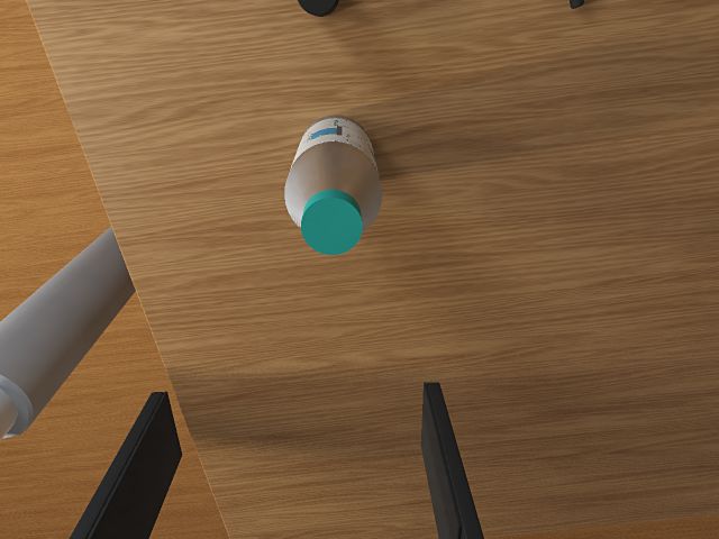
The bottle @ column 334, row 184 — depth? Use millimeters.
242 mm
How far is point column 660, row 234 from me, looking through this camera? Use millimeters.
407 mm
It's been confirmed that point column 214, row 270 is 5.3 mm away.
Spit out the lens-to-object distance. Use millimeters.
Roughly 410 mm. The 5.3 mm figure must have the wrong number or unit.
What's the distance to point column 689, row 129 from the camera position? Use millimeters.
367 mm
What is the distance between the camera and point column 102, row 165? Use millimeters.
366 mm
